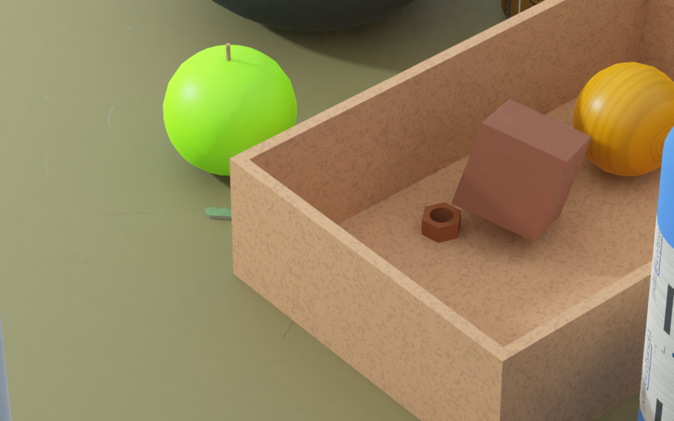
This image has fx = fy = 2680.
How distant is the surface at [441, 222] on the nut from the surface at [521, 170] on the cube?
About 0.07m
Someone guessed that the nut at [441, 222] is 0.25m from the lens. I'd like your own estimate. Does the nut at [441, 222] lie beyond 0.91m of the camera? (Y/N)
Y
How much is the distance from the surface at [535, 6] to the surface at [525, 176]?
About 0.12m
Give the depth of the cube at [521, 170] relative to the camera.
About 1.37m
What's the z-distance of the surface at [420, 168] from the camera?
About 1.44m
